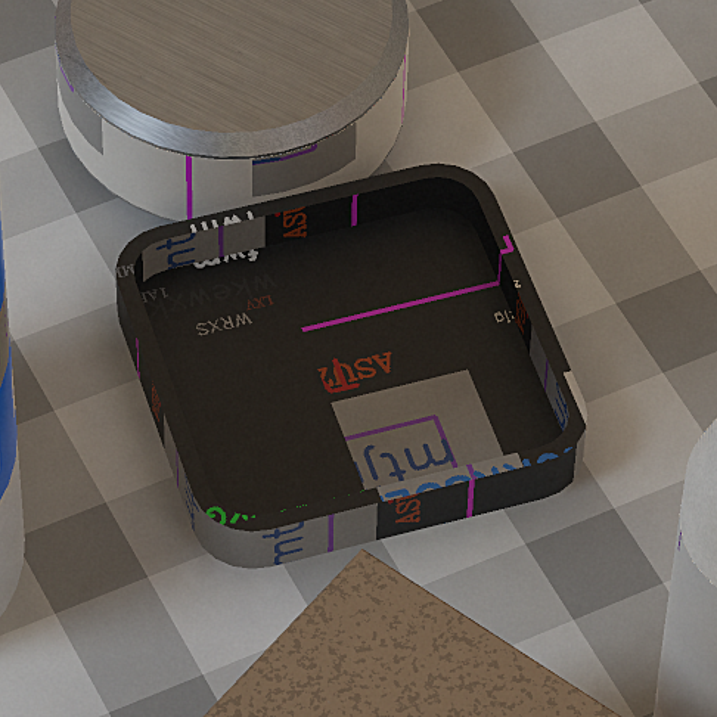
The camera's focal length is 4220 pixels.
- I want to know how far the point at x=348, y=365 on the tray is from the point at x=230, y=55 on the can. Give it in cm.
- Approximately 8 cm.
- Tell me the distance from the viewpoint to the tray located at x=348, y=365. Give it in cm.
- Approximately 98.2 cm.
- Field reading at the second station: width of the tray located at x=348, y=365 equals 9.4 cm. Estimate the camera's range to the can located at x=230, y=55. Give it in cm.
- Approximately 99.7 cm.
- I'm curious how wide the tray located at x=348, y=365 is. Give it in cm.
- 9.4 cm.
